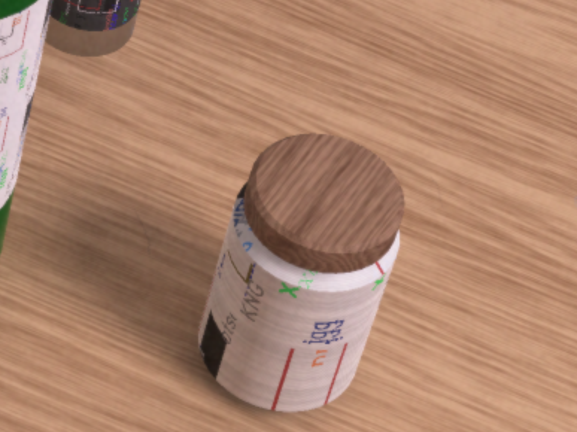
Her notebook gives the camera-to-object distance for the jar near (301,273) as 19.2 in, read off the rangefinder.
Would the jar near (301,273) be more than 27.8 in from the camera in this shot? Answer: no
